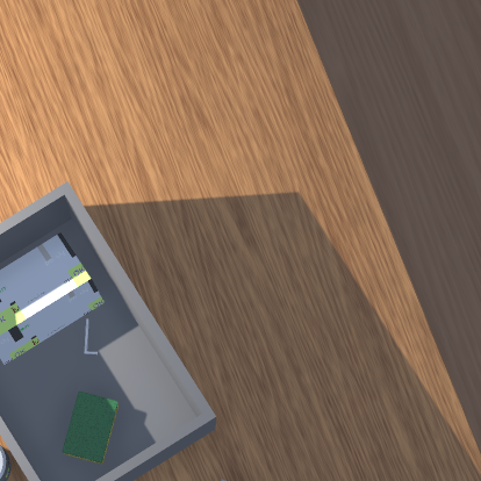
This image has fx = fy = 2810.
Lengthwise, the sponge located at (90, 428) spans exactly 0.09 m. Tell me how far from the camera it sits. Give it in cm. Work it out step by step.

Physical size = 9.0 cm (your figure)
Edges: (82, 458), (99, 396)
Size in the image = √((99 - 82)² + (458 - 396)²) = 64 px
Depth = focal length × physical size / size in the image = 2810 × 9.0 / 64 = 395.2 cm
